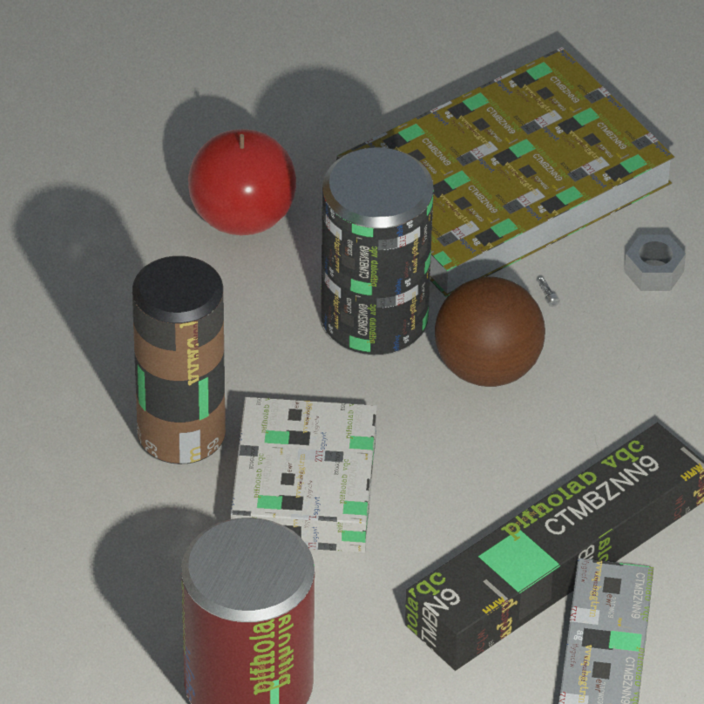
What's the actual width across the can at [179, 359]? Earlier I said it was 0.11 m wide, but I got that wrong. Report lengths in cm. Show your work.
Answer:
Depth ≈ 251.2 cm
Edges: (135, 360), (224, 359)
Apparent size = √((224 − 135)² + (360 − 359)²) = 89 px
Focal length ≈ 4290 px
Physical size = depth × apparent size / focal length = 251.2 × 89 / 4290 = 5.2 cm
